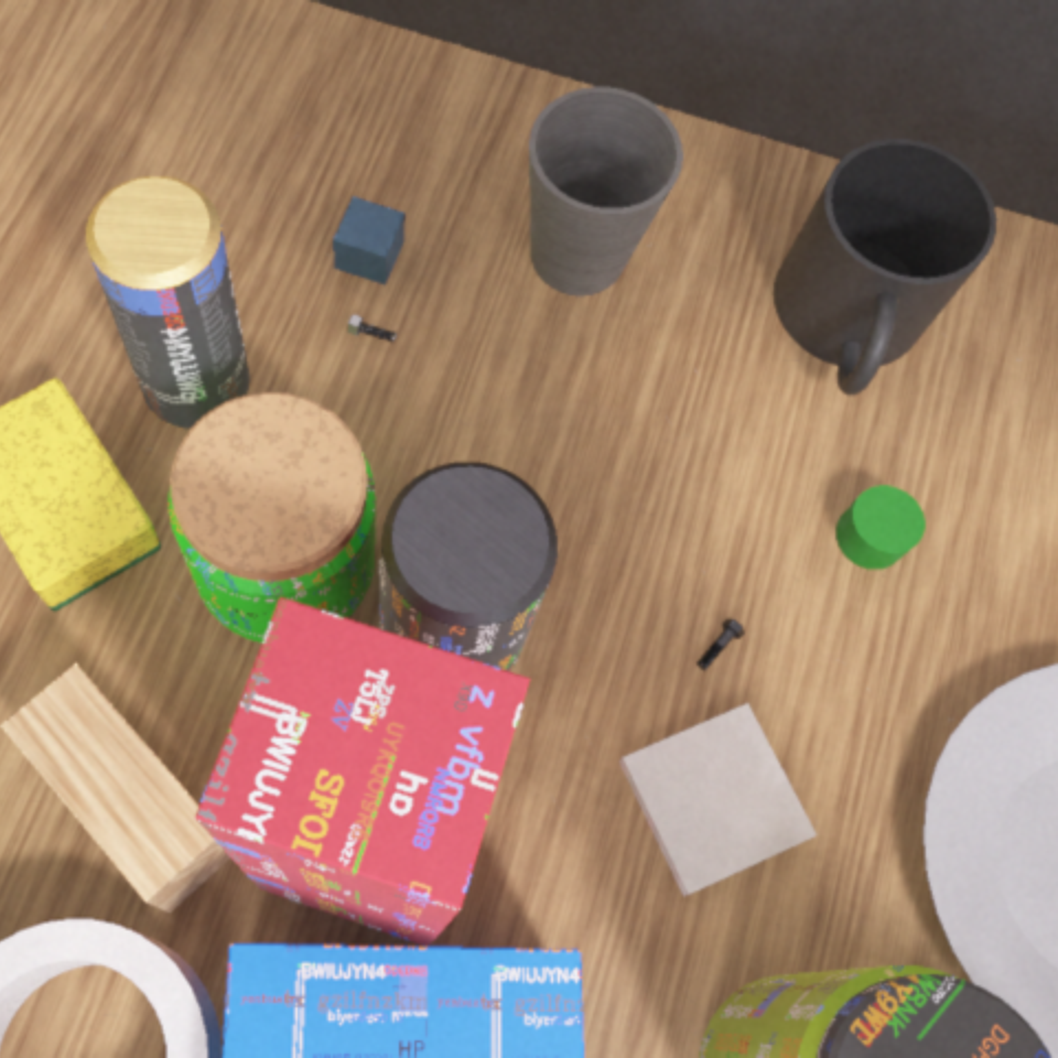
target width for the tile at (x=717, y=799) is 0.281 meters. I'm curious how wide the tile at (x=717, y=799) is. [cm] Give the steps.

Distance from the camera ~ 54.1 cm
Endpoints: (653, 827), (780, 767)
Size in pixels = sqrt((780 - 653)**2 + (827 - 767)**2) = 140 px
Focal length ~ 1240 px
Physical size = distance from the camera * size in pixels / focal length = 54.1 * 140 / 1240 = 6.1 cm
